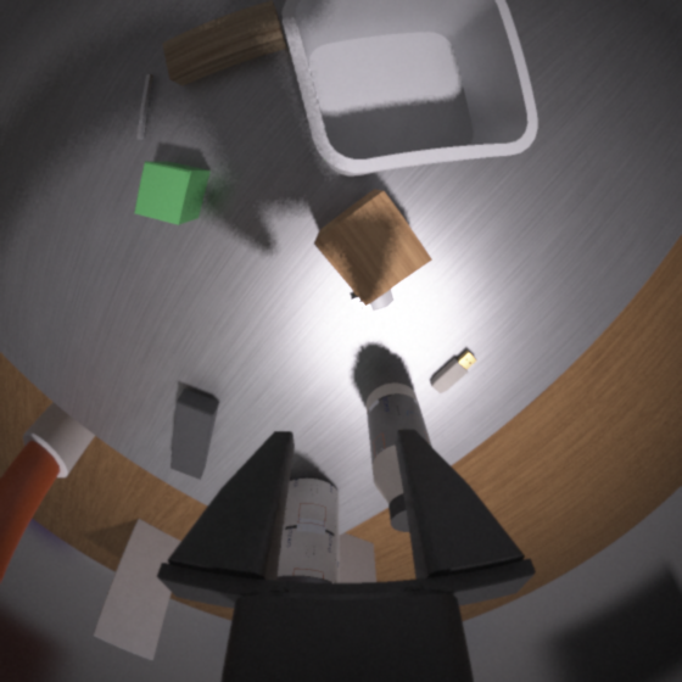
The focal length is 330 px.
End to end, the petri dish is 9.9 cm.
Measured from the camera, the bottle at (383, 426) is 23.5 cm away.
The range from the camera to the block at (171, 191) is 17 cm.
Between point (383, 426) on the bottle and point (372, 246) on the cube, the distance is 13 cm.
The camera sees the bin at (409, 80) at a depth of 16.6 cm.
